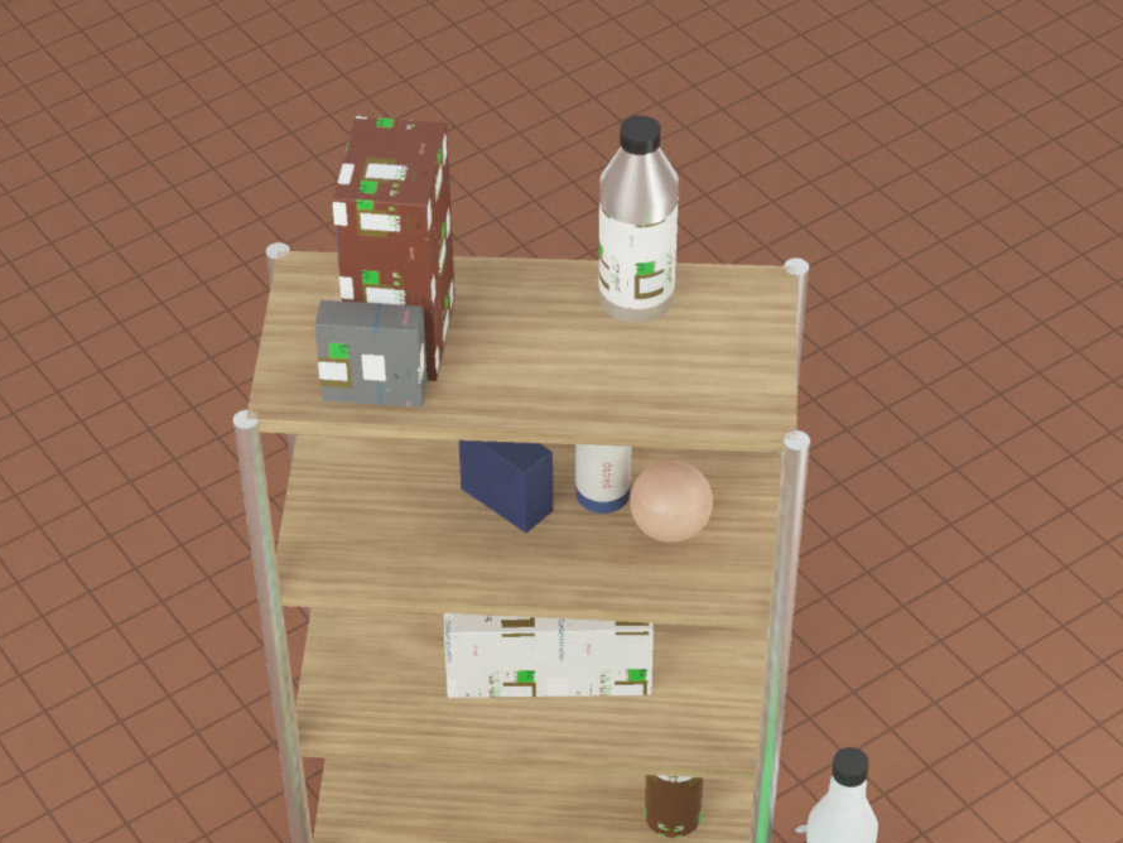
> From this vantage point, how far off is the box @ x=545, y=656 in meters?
2.27 m
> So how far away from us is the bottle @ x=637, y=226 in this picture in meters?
1.96 m
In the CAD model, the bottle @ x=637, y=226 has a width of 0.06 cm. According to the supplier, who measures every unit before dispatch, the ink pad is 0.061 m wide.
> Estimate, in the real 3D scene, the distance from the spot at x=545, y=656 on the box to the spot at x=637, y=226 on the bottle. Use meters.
0.46 m
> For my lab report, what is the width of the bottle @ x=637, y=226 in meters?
About 0.06 m, going by the photo. Is 0.06 cm a typo?
